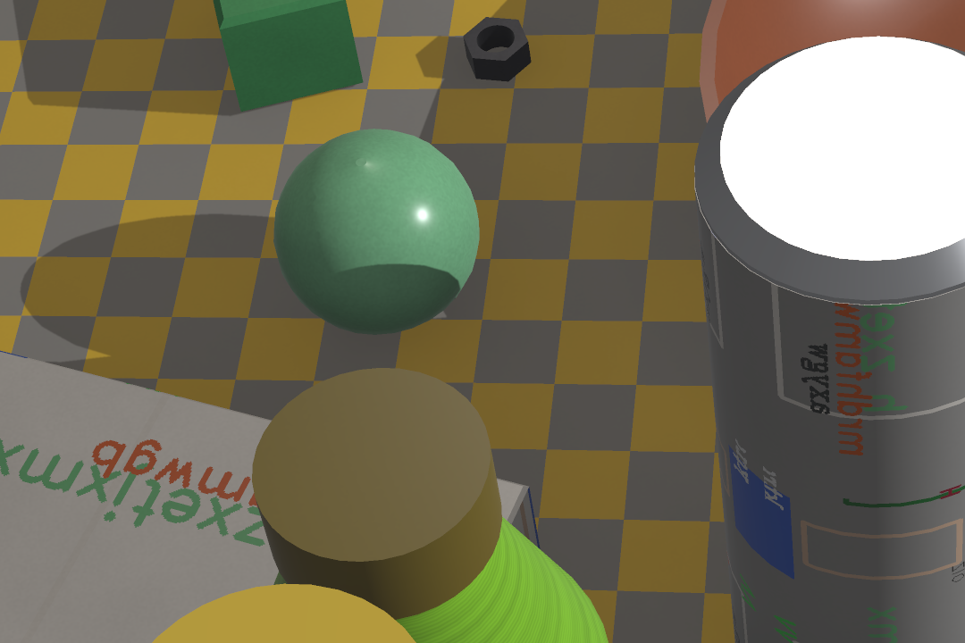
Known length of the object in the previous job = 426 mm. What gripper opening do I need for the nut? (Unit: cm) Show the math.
Depth ≈ 62.2 cm
Opposite edges: (467, 54), (528, 43)
Size in the image = √((528 - 467)² + (54 - 43)²) = 62 px
Focal length ≈ 2840 px
Actual size = depth · size in the image / focal length = 62.2 · 62 / 2840 = 1.4 cm
